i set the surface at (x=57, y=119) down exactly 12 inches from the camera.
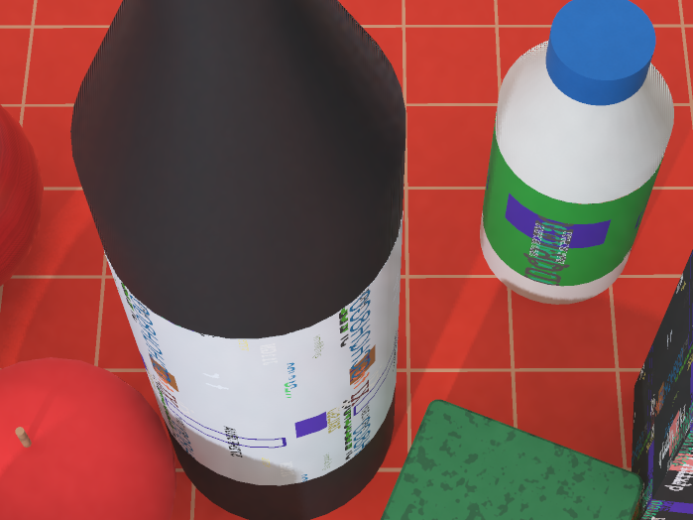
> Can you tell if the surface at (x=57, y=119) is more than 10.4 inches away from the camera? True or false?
true
